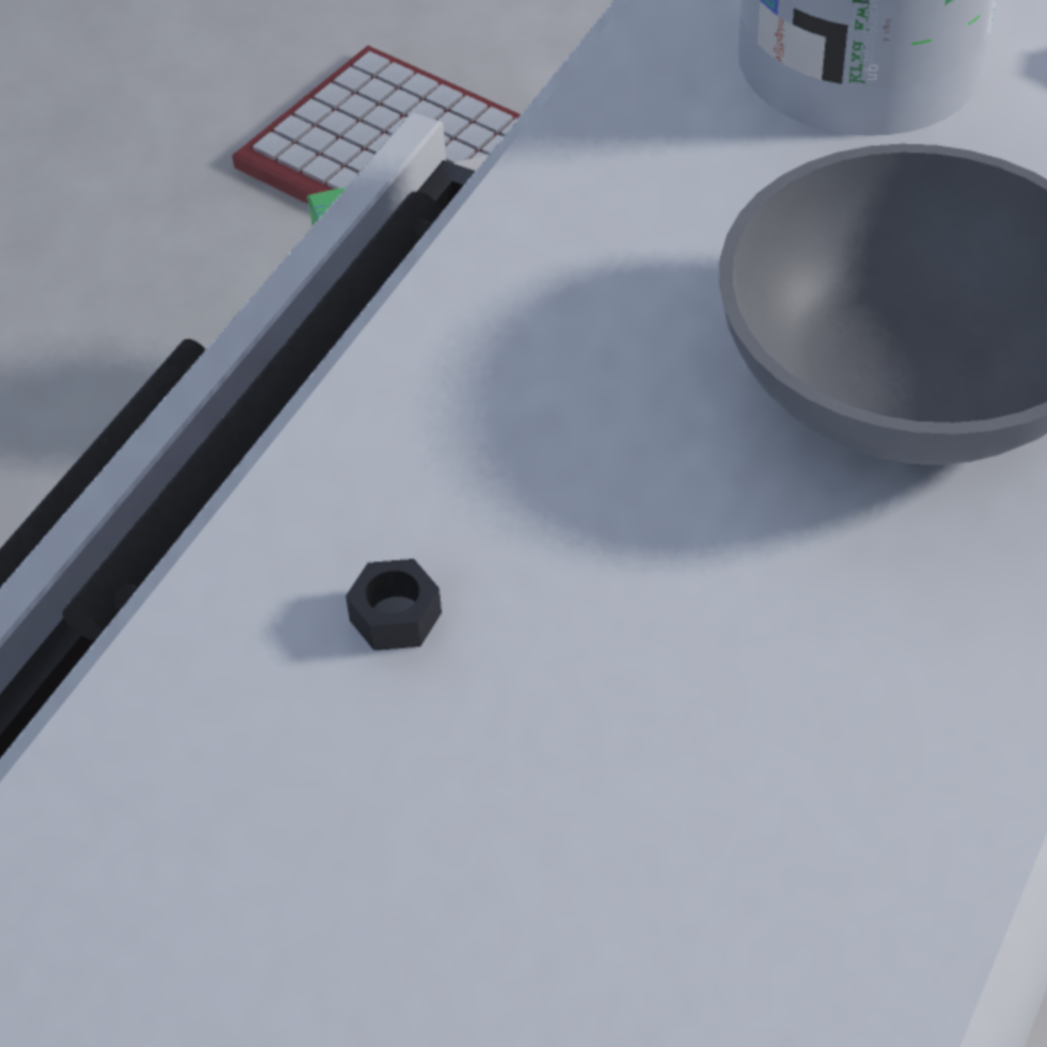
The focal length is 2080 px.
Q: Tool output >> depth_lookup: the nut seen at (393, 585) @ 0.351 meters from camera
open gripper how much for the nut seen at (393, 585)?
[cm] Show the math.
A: Depth ~ 35.1 cm (from the question)
Edges: (348, 608), (439, 600)
Apparent size = sqrt((439 - 348)**2 + (608 - 600)**2) = 91 px
Actual size = depth * apparent size / focal length = 35.1 * 91 / 2080 = 1.5 cm
